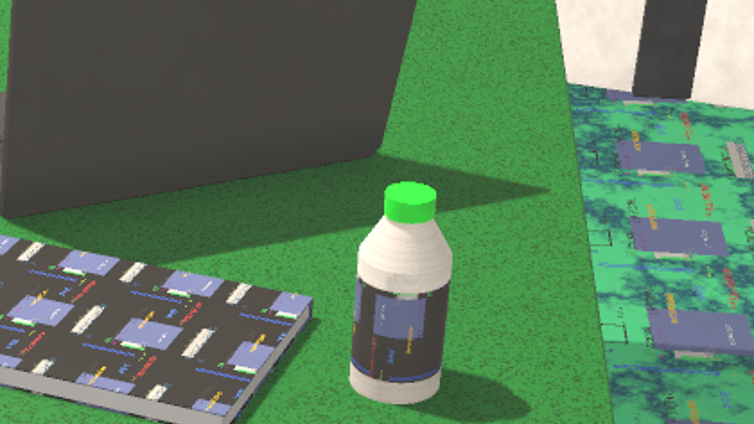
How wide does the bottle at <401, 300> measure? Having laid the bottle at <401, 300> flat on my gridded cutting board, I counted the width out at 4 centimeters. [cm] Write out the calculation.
Physical span ≈ 4.0 cm (given)
Answer: 4.0 cm
